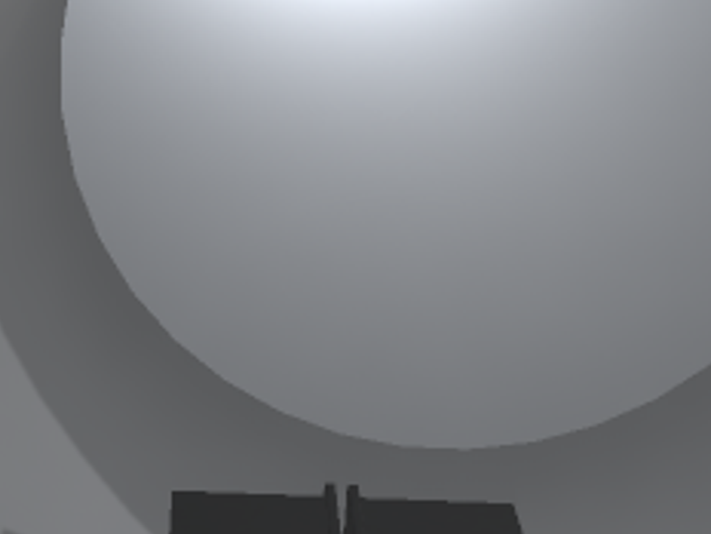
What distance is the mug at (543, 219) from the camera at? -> 6.5 inches
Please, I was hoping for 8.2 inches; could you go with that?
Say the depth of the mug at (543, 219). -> 6.5 inches
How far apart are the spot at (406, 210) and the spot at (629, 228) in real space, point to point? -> 0.9 inches
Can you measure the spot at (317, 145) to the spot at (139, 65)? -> 0.8 inches
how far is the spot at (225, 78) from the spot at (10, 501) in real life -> 2.2 inches
